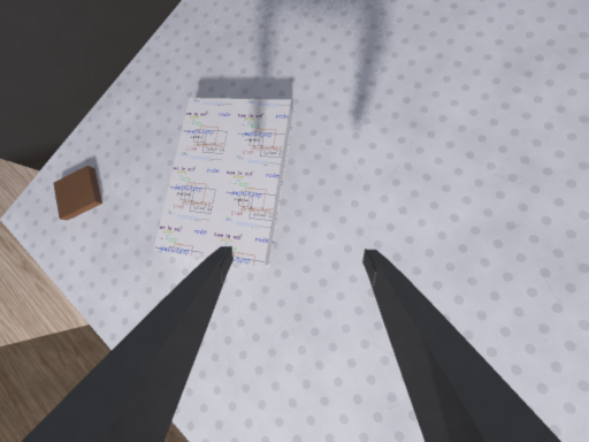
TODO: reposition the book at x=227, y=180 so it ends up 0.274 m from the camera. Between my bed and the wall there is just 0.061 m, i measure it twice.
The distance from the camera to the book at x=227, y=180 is 0.249 m.
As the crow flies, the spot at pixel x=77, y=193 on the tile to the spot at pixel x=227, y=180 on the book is 0.207 m.
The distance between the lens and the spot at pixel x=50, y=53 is 0.447 m.
